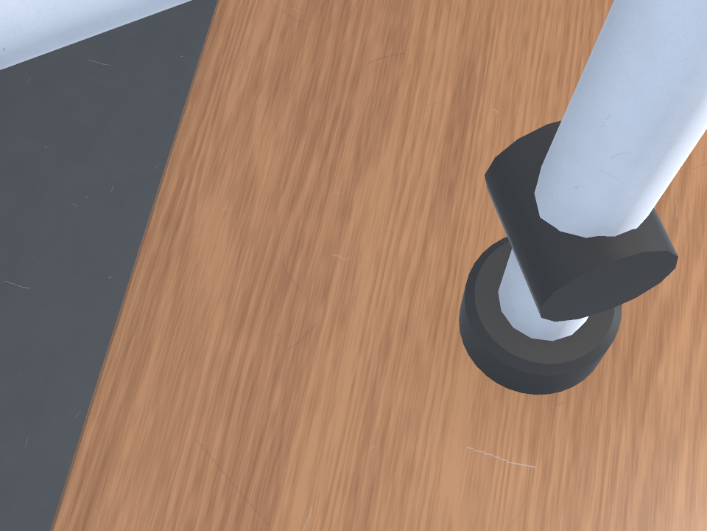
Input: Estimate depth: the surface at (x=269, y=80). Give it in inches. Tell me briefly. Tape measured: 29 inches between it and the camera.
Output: According to the information above, 29 inches.
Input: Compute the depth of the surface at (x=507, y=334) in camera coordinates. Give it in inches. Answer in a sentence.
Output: The depth is 23.7 inches.
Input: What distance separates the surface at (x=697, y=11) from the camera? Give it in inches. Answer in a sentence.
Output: It's 13.3 inches away.
